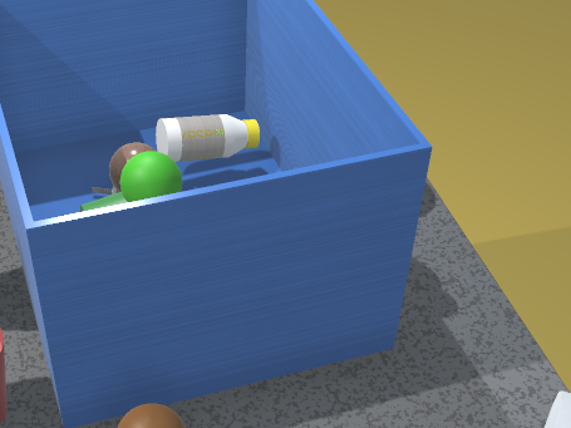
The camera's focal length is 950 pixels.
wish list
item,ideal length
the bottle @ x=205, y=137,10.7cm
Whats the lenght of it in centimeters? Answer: Around 10.8 centimetres.
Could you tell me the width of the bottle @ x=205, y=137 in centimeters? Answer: Around 4.3 centimetres.
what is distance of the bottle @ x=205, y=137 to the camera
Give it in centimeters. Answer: Around 96.9 centimetres.
